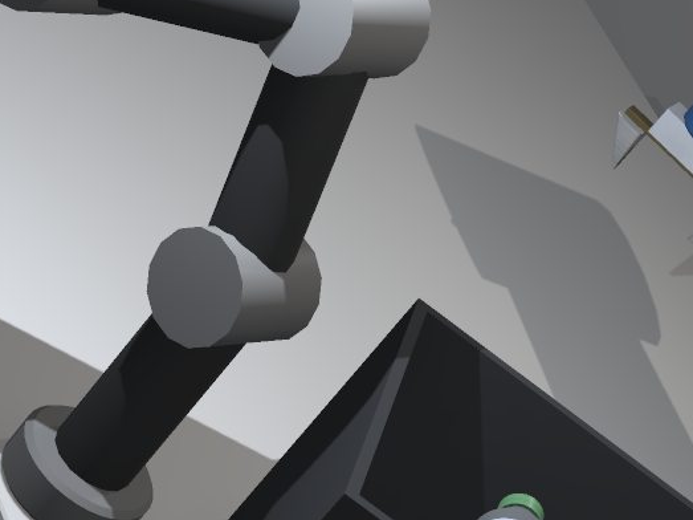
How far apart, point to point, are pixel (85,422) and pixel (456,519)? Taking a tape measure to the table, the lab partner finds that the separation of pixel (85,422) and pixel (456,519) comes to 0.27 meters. 0.27 meters.
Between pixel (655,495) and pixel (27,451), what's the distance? 0.41 meters.
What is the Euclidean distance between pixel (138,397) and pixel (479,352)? 0.23 meters.
